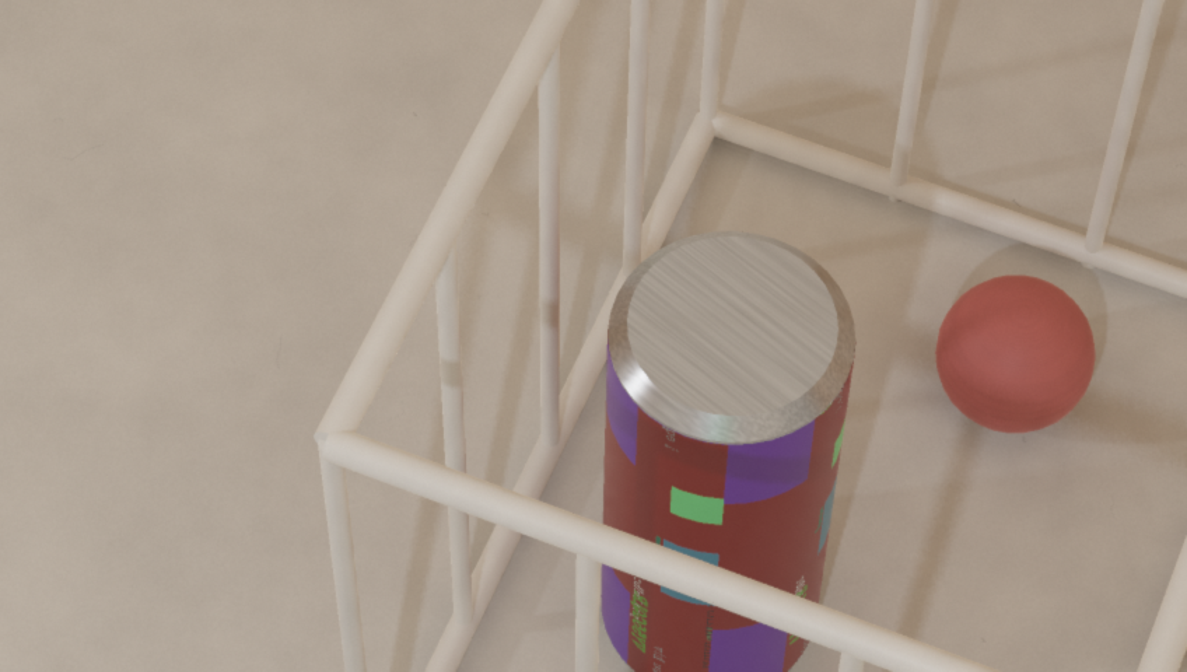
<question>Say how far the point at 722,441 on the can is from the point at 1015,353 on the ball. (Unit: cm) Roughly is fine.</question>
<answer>14 centimeters.</answer>
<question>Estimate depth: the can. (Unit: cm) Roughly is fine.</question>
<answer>71 centimeters.</answer>
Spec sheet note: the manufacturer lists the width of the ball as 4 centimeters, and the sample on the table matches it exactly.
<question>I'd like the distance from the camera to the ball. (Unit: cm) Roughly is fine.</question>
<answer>85 centimeters.</answer>
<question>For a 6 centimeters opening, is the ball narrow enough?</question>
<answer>Yes.</answer>
